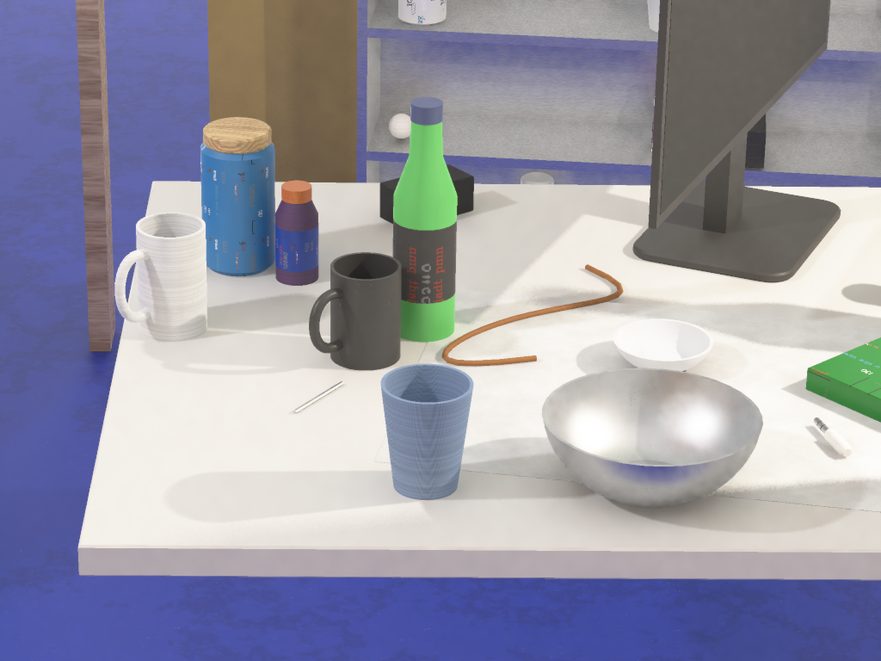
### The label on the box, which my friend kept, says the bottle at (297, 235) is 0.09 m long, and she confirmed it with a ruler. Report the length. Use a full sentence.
The longest visible dimension of the bottle at (297, 235) is 0.09 m.

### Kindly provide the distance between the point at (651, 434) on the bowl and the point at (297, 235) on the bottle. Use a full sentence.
As the crow flies, the point at (651, 434) on the bowl to the point at (297, 235) on the bottle is 0.41 m.

